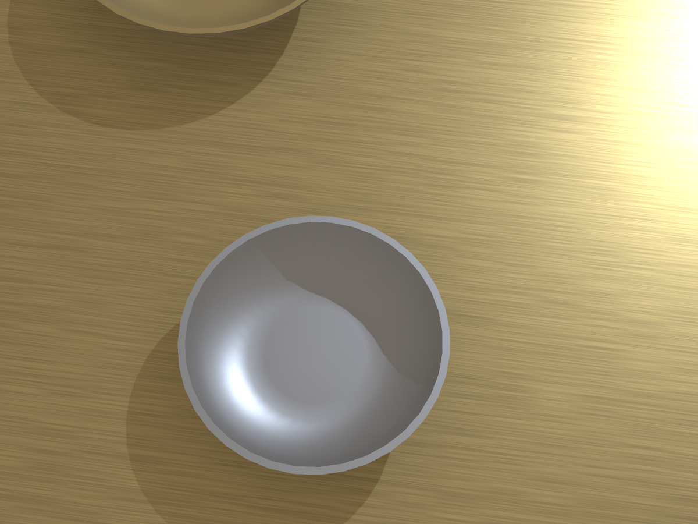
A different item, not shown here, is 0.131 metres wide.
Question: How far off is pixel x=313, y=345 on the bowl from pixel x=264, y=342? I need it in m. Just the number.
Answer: 0.021

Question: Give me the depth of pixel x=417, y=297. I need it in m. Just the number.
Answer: 0.378

